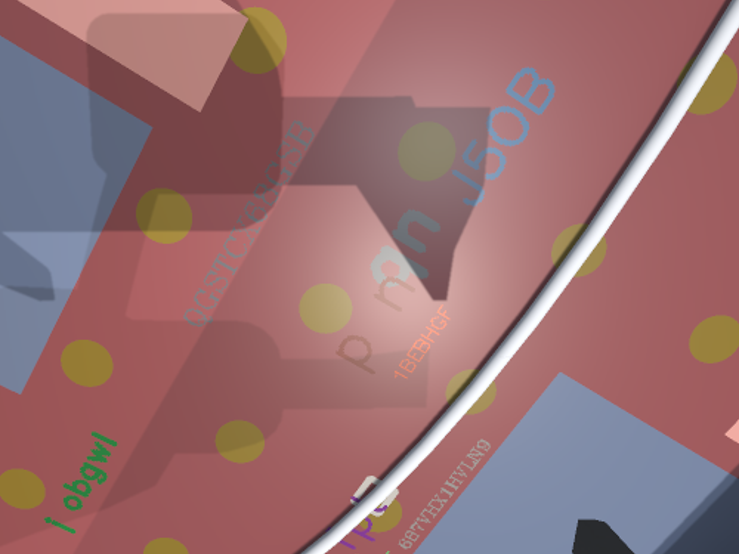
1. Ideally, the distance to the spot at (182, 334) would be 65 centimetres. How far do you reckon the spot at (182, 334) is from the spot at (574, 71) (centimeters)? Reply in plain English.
Approximately 14.3 centimetres.
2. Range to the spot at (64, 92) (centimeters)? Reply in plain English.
The spot at (64, 92) sits about 13.8 centimetres away.
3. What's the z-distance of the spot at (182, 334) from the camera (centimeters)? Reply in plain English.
The depth is 16.1 centimetres.
